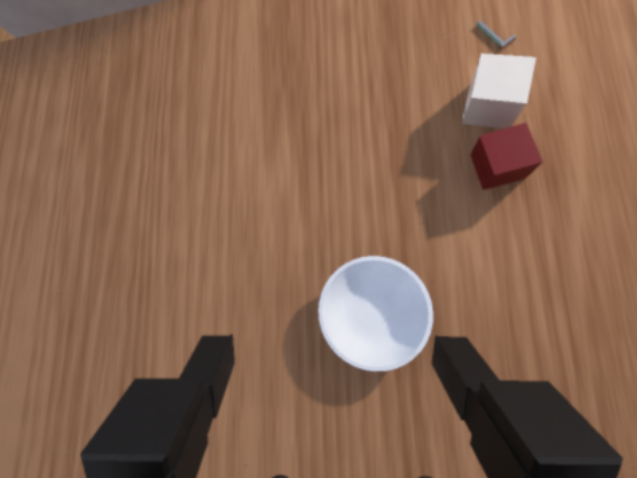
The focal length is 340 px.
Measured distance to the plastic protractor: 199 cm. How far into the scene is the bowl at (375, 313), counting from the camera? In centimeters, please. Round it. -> 27 cm
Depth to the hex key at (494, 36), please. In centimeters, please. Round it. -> 30 cm
